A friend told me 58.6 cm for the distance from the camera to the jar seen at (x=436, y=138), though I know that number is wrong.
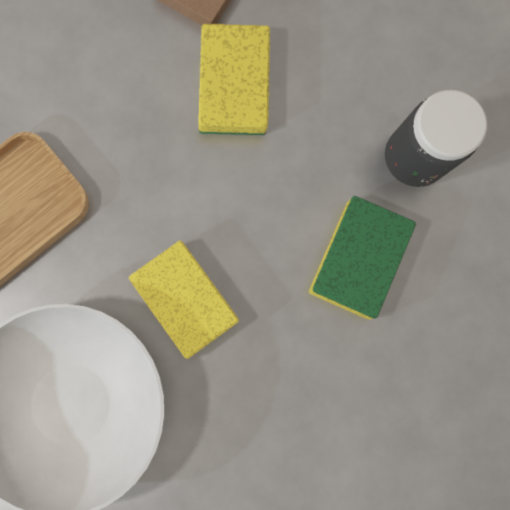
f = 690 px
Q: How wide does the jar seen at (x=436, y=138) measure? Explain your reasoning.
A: Distance from the camera ≈ 60.2 cm
Edge pixels: (410, 114), (460, 163)
Size in the image = √((460 - 410)² + (163 - 114)²) = 70 px
Actual size = distance from the camera × size in the image / focal length = 60.2 × 70 / 690 = 6.1 cm
